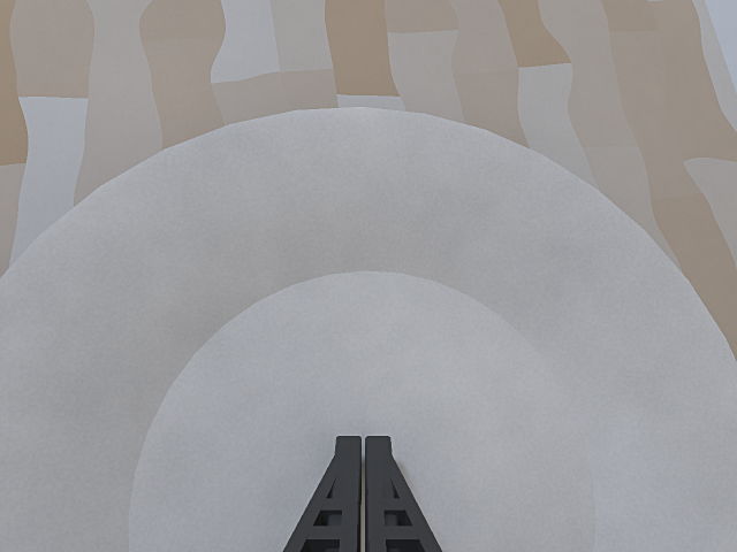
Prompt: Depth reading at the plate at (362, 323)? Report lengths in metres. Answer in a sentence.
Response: The depth is 0.125 metres.

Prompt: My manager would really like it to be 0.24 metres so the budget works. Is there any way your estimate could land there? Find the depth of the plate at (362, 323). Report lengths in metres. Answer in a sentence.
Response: It's roughly 0.125 metres from the lens.

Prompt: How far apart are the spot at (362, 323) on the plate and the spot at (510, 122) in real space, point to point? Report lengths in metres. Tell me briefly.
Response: roughly 0.084 metres

